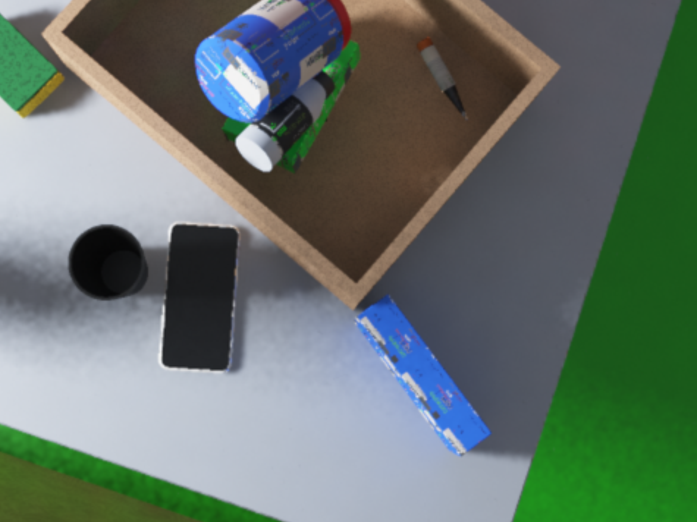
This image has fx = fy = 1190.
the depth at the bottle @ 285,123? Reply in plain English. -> I'd estimate 1134 millimeters.
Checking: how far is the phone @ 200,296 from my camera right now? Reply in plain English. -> 1235 millimeters, roughly.
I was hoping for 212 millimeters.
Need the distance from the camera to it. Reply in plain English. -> Around 1235 millimeters.
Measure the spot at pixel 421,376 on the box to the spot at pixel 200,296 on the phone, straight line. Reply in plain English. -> It's about 251 millimeters.
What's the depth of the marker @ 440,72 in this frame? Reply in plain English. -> 1256 millimeters.
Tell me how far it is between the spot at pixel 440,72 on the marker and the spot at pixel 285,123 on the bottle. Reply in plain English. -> About 209 millimeters.
